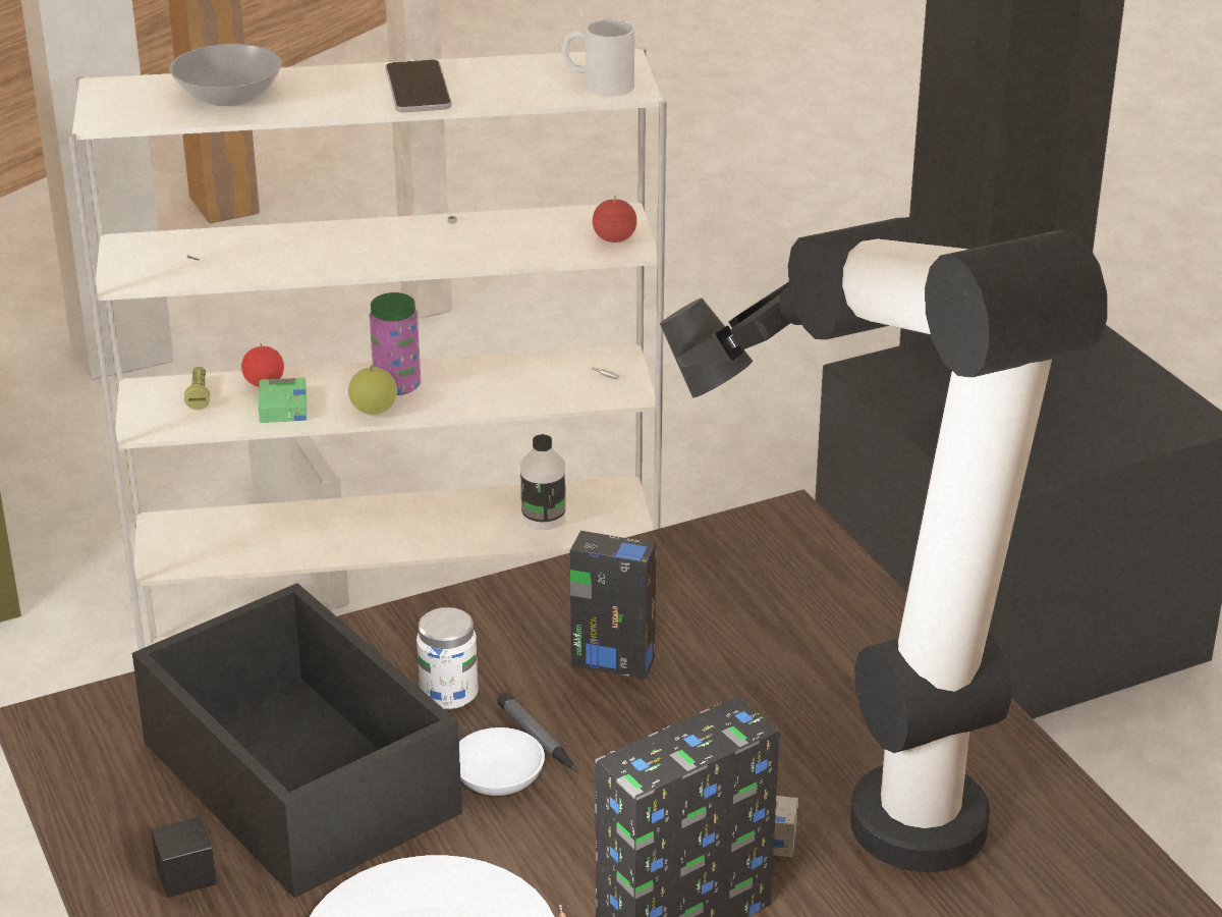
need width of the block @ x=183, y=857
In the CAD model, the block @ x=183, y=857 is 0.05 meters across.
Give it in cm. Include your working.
Actual size ≈ 5.0 cm, as given
There's nothing to calculate: the width is 5.0 cm.
